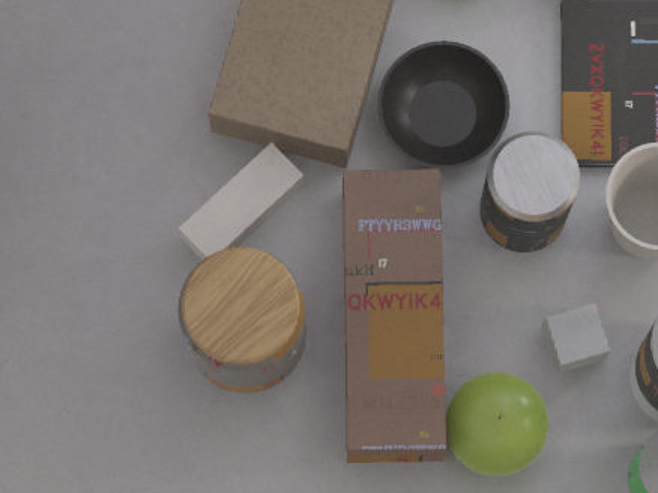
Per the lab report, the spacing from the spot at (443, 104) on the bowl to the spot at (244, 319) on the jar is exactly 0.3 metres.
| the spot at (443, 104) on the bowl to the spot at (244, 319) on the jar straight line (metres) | 0.3 |
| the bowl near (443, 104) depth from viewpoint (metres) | 2.5 |
